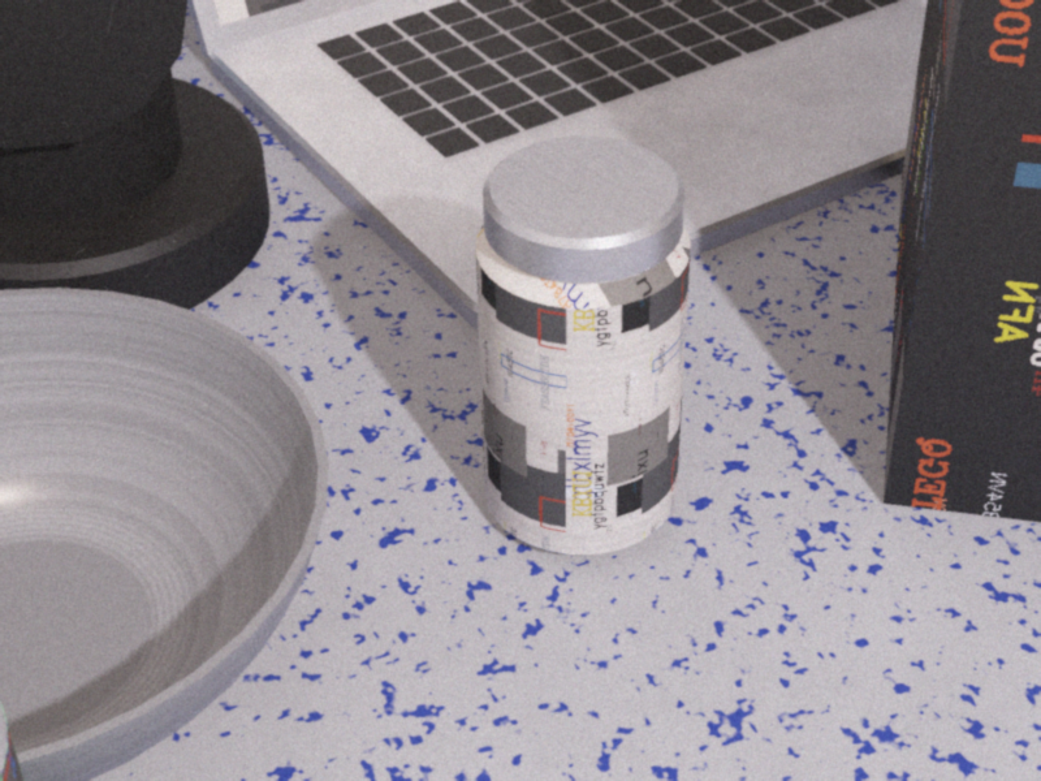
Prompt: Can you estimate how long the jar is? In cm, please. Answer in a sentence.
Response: The span of the jar along its longest direction is 12.7 cm.

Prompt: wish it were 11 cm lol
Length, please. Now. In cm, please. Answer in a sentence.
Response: The overall length of the jar works out to 12.7 cm.

